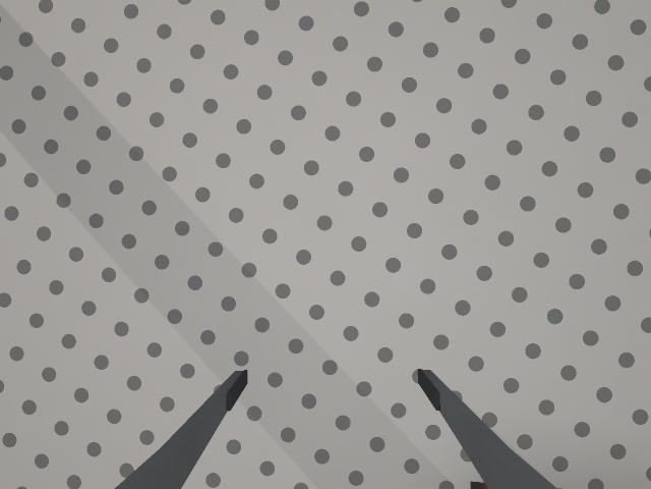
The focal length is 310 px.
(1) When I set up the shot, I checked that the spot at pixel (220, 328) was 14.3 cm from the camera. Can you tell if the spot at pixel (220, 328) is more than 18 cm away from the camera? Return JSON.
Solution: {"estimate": false}
